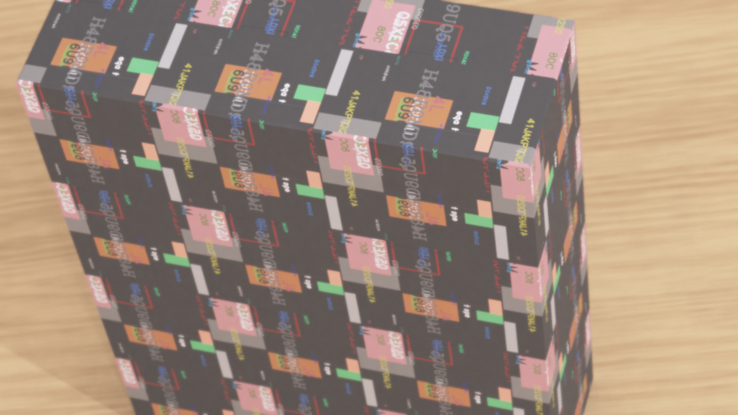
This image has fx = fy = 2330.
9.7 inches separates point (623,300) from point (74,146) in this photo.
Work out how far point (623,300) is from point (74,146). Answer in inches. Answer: 9.7 inches
